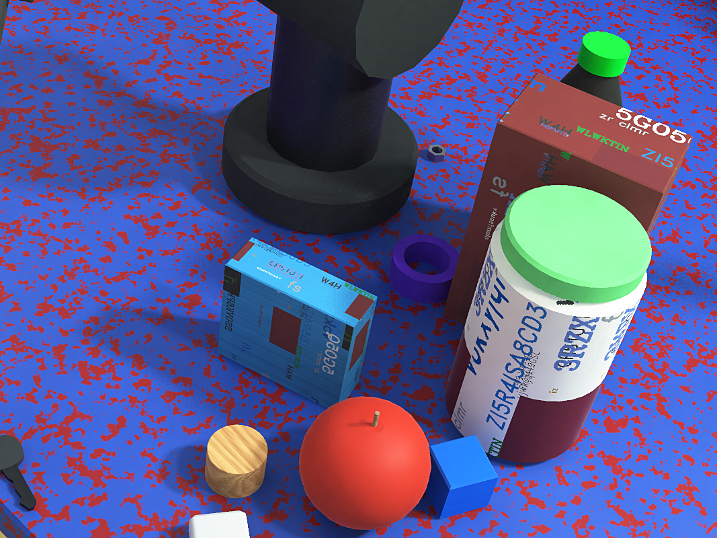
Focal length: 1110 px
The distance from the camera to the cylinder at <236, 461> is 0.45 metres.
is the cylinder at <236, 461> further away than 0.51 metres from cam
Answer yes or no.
no
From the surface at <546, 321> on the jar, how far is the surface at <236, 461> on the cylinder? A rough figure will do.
~0.14 metres
